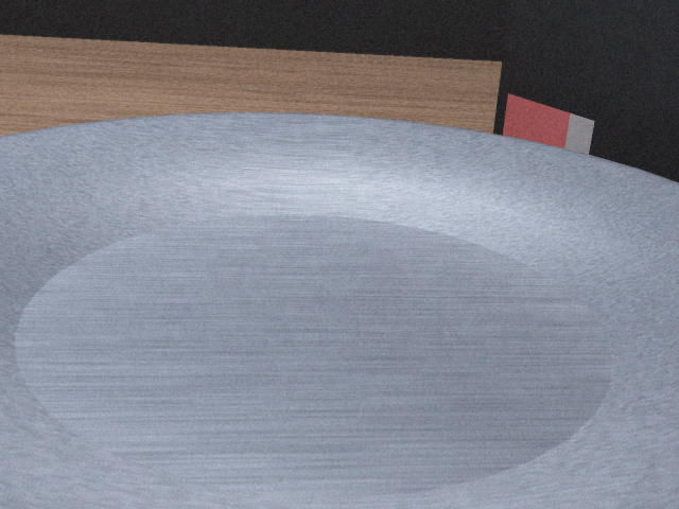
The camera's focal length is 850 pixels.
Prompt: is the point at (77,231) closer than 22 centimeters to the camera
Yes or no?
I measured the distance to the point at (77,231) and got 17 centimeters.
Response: yes

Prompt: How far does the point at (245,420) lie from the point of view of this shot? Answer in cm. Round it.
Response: The depth is 12 centimeters.

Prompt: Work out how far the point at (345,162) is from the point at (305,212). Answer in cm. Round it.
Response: 2 centimeters

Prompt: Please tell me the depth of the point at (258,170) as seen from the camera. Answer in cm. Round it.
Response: That's 20 centimeters.

